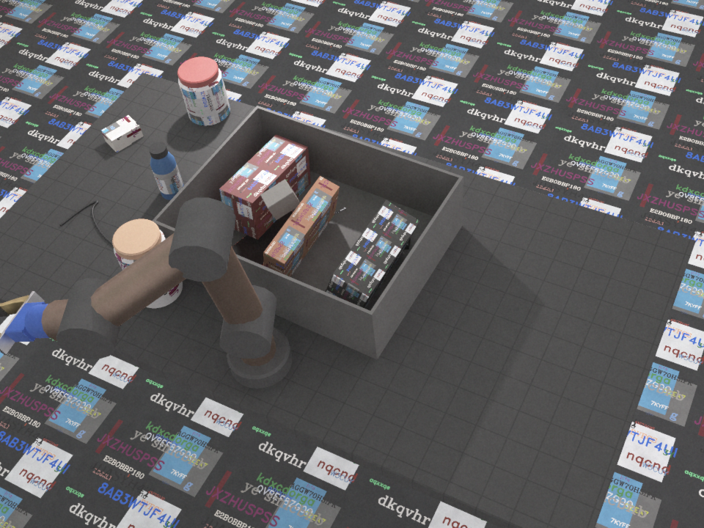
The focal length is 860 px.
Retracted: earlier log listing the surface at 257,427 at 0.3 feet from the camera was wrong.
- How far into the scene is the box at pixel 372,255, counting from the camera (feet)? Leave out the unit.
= 4.2
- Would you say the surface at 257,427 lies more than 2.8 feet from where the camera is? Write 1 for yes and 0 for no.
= 1
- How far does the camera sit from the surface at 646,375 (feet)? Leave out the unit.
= 4.1
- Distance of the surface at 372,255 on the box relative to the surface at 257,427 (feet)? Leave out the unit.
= 2.9
